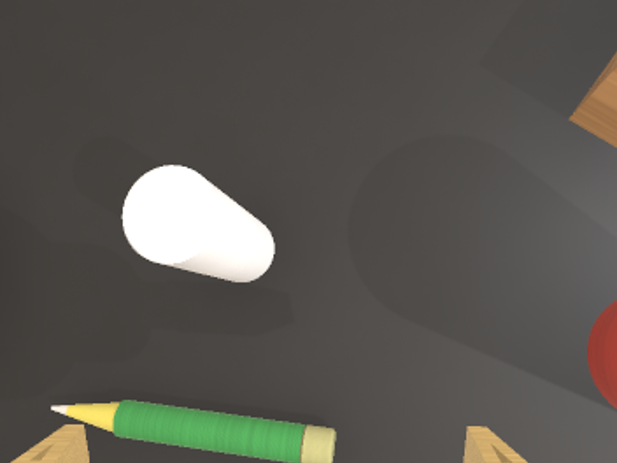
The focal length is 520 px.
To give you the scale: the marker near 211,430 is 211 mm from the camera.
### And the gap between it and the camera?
It's 211 mm away.

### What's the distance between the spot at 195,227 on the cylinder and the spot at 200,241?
I get 5 mm.

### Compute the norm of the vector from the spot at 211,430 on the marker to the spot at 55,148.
156 mm

